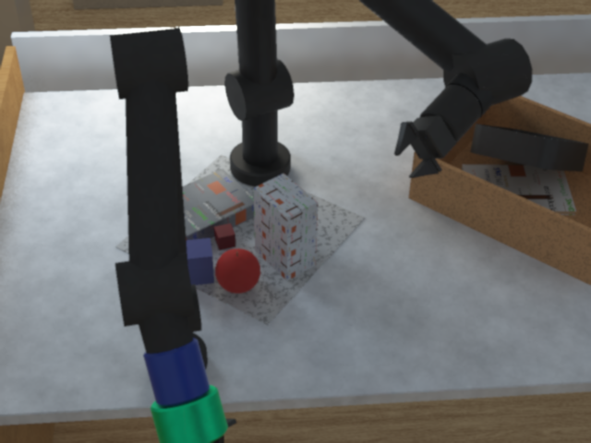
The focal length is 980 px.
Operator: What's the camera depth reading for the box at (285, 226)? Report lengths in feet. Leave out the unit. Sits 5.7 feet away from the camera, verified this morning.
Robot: 5.7
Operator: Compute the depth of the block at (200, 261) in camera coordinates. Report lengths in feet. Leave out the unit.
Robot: 5.8
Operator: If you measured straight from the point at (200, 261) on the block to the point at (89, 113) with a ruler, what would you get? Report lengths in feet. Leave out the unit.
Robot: 2
